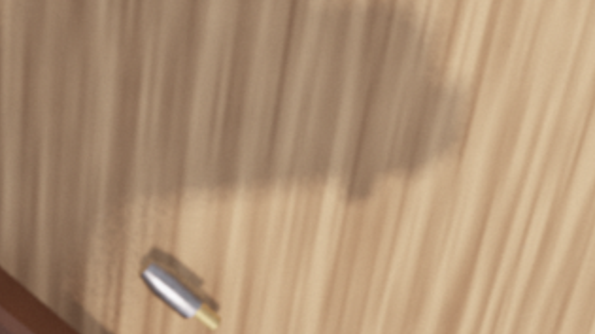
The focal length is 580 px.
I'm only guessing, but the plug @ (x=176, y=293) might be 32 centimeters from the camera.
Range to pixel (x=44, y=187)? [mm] Roughly 166 mm.
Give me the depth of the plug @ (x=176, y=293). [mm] Roughly 176 mm.
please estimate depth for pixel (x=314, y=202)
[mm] Roughly 196 mm.
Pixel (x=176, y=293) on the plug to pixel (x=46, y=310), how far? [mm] Roughly 42 mm.
